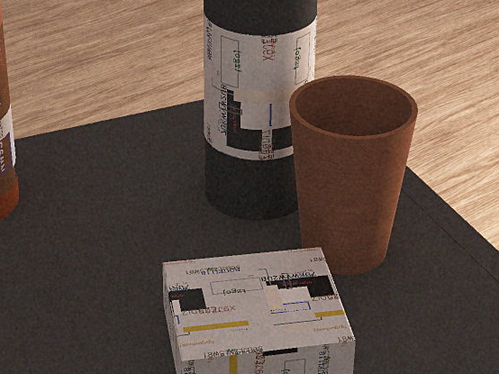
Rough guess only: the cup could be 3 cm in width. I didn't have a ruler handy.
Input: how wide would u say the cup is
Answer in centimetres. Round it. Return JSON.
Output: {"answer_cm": 6}
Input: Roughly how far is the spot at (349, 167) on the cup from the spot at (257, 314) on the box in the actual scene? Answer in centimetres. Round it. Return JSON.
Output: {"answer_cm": 9}
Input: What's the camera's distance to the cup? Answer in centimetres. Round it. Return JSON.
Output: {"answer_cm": 63}
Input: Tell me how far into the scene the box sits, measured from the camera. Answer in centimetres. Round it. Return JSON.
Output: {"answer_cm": 60}
